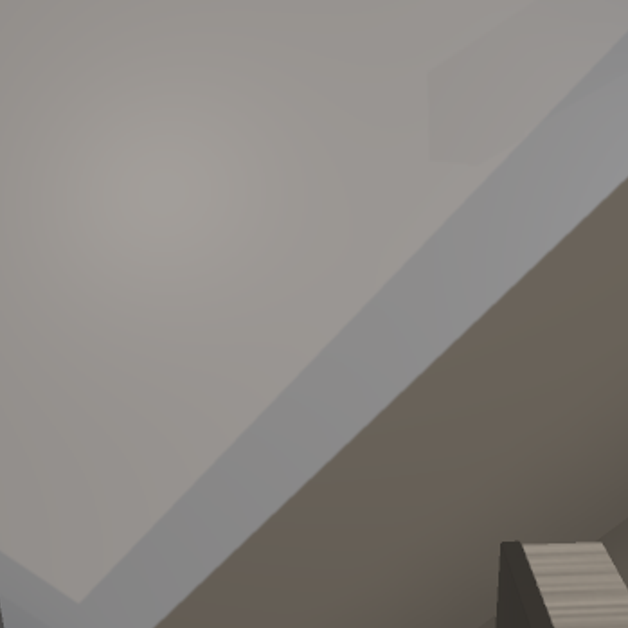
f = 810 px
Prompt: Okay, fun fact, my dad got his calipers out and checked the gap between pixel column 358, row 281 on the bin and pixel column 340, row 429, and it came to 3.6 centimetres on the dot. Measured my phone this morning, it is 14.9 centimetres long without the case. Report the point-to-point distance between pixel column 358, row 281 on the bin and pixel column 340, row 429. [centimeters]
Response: 3.6 centimetres

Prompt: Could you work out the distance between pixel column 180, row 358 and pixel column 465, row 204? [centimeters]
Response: 7.1 centimetres

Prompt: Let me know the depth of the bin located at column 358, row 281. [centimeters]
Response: 16.5 centimetres

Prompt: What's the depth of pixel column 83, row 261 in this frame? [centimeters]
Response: 17.4 centimetres

